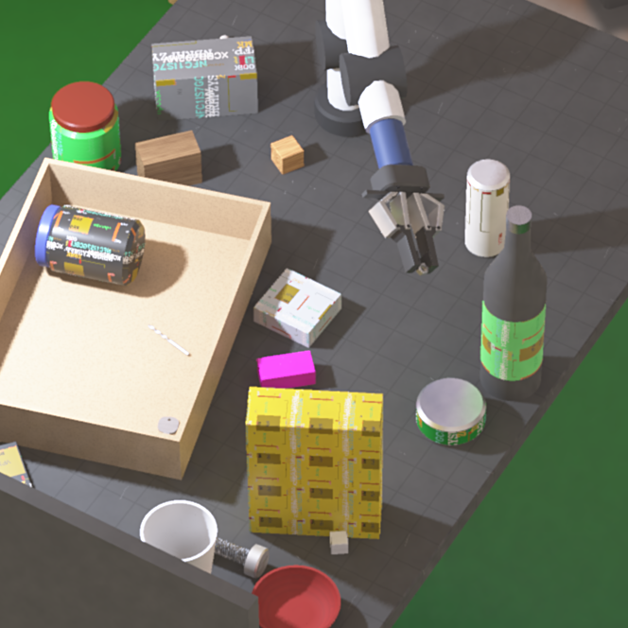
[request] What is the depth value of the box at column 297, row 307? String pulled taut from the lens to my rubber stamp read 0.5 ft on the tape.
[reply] Looks like 15 ft.
